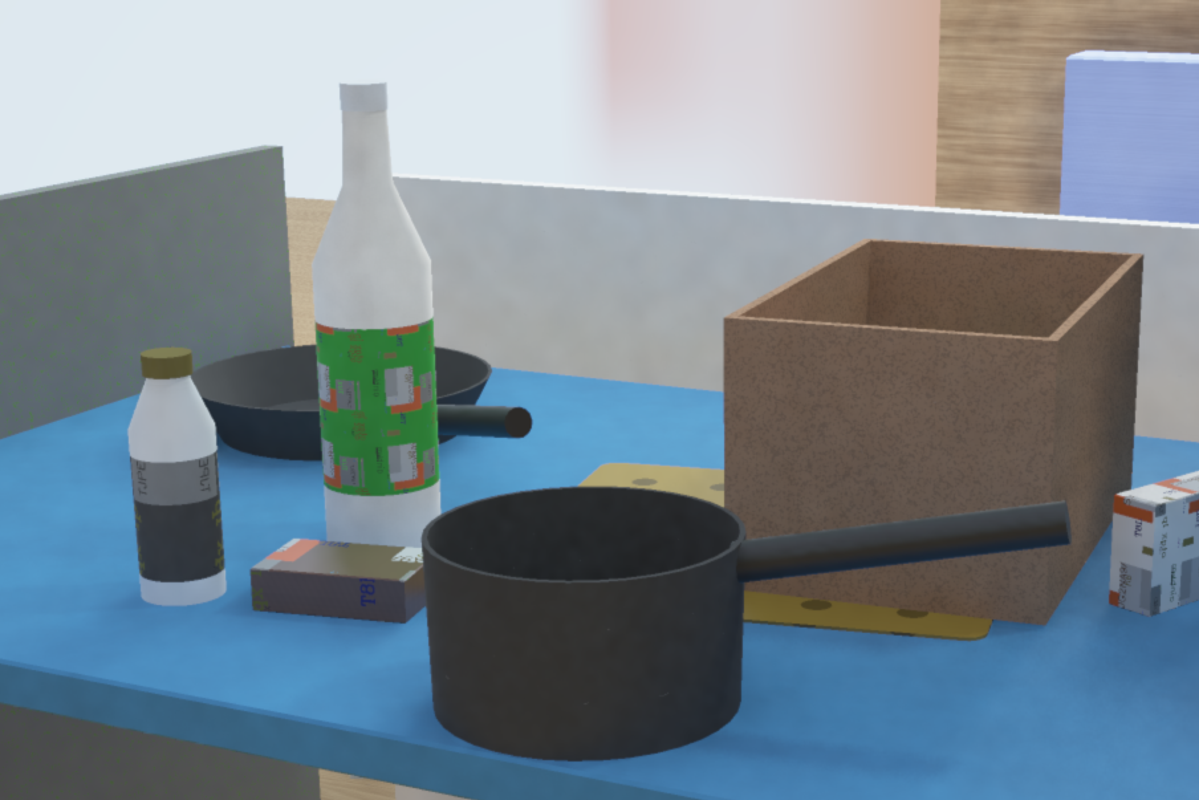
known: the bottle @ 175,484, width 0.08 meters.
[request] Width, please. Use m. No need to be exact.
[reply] 0.08
